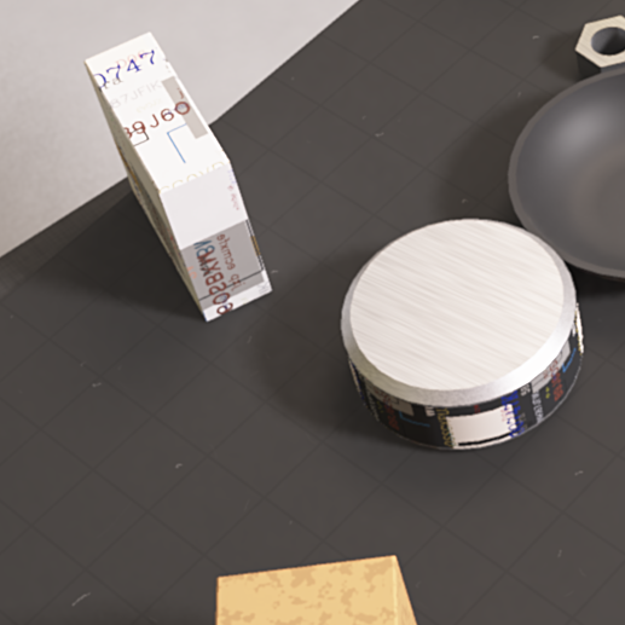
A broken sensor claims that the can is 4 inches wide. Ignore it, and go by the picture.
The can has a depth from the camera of 30 inches.
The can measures 3 inches across.
